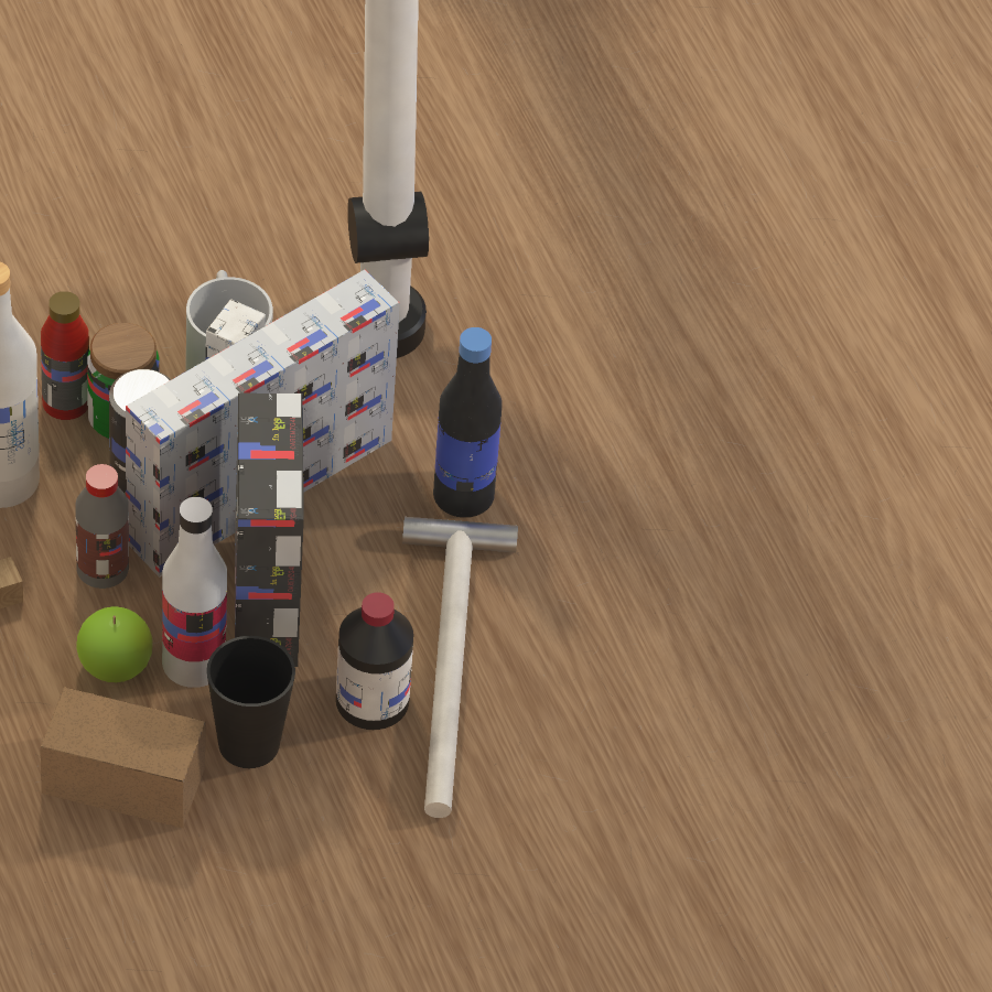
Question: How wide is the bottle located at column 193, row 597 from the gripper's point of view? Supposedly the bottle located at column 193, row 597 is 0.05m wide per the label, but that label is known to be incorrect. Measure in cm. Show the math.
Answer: Depth ≈ 480.0 cm
Edges: (162, 592), (226, 592)
Size in the image = 226 − 162 = 64 px
Focal length ≈ 5180 px
True size = depth × size in the image / focal length = 480.0 × 64 / 5180 = 5.9 cm
